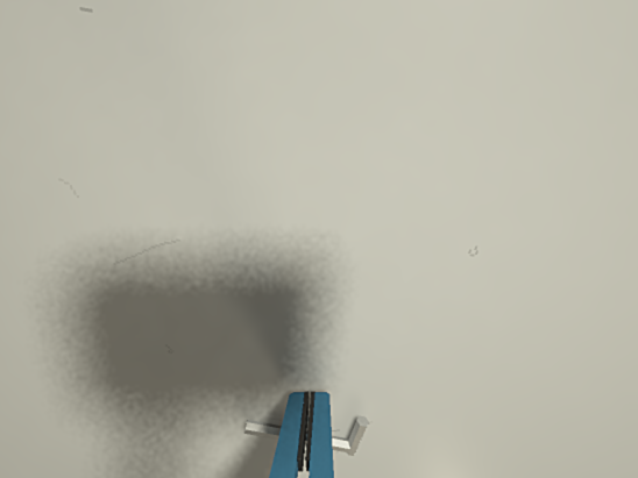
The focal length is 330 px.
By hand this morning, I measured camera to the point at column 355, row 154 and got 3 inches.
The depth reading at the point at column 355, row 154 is 3 inches.
